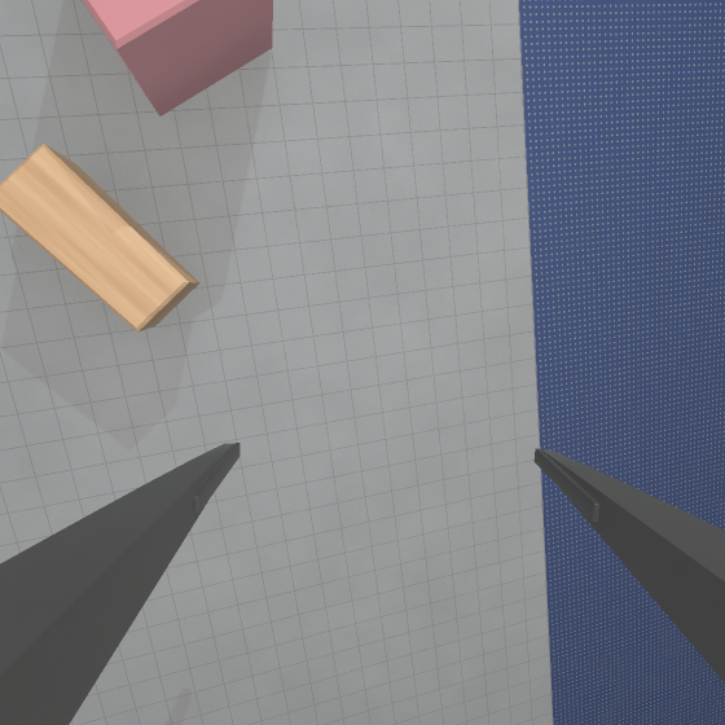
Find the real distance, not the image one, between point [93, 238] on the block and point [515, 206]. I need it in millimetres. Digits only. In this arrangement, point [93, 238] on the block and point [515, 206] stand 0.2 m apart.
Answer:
200
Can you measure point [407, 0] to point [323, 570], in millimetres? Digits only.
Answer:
294
